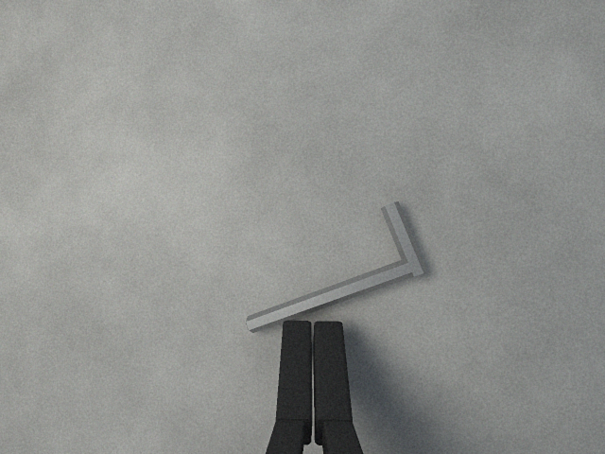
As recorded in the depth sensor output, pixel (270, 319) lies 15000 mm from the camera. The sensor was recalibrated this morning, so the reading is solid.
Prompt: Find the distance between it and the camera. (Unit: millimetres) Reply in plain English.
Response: Roughly 129 mm. The 15000 mm figure must have the wrong number or unit.

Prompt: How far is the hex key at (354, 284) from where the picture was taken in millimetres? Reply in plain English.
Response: I'd say 122 mm.

